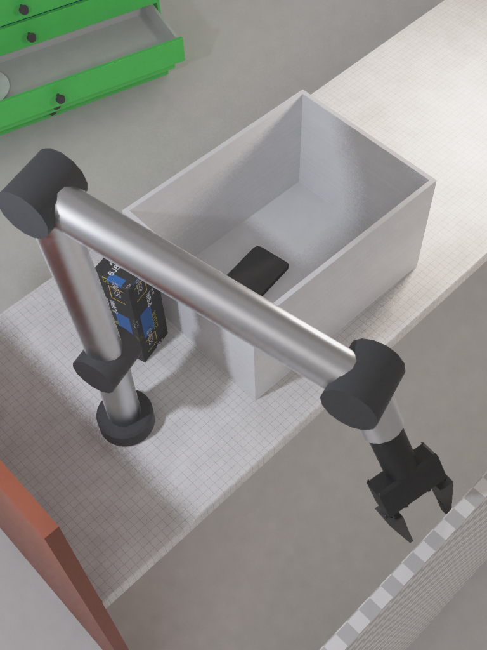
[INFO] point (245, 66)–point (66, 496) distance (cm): 190
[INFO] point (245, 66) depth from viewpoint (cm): 282
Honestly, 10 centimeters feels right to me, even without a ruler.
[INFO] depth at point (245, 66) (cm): 282
